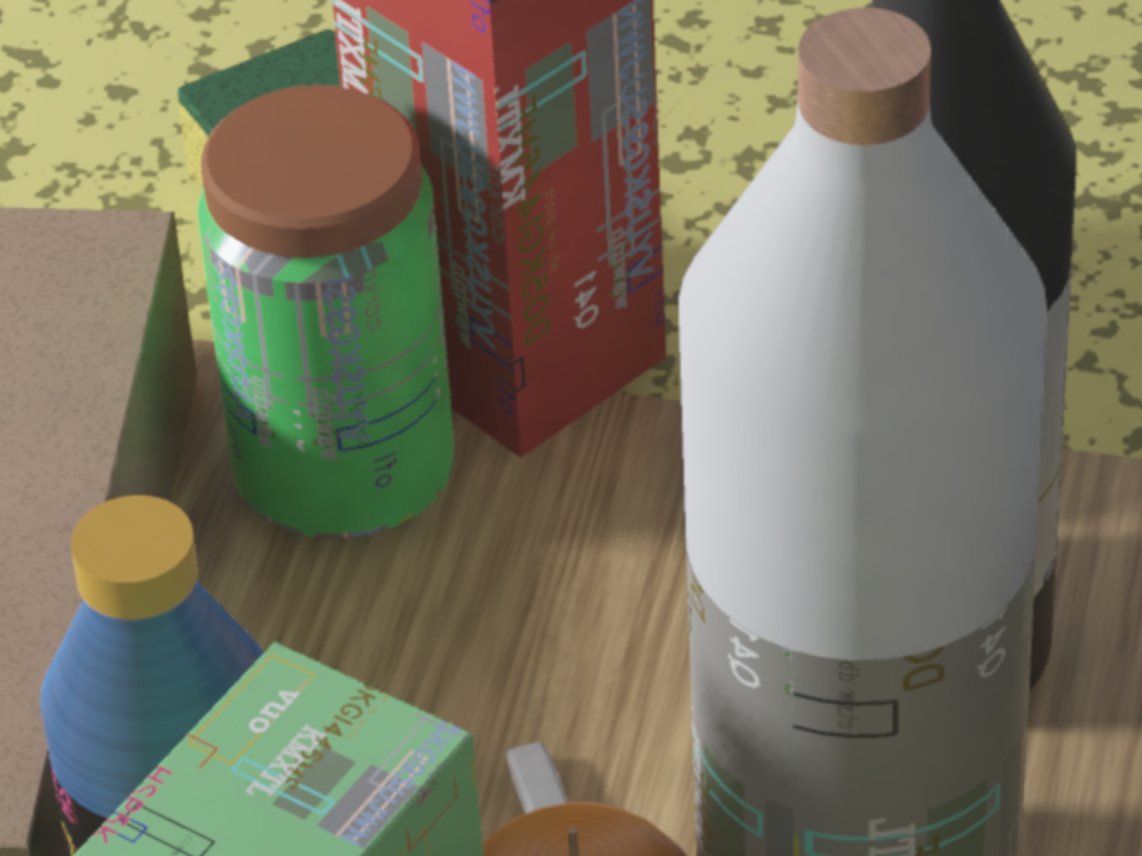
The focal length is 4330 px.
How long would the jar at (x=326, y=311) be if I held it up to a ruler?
138 millimeters
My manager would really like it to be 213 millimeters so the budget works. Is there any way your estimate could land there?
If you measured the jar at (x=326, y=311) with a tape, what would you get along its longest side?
138 millimeters
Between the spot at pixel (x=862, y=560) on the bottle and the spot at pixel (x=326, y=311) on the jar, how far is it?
259 millimeters
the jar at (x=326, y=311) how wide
67 millimeters
